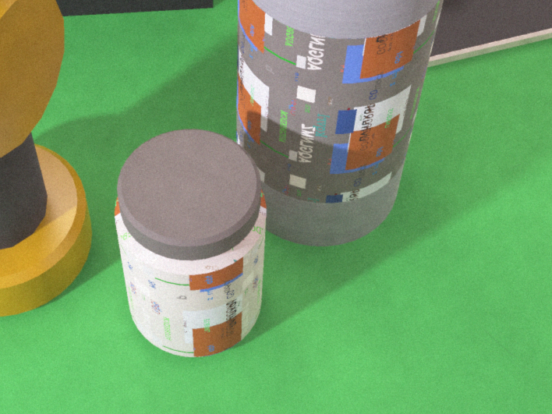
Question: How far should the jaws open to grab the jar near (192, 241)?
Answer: 6.2 cm

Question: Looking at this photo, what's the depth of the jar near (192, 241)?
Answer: 39.8 cm

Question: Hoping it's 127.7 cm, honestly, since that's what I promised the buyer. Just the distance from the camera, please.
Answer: 39.8 cm

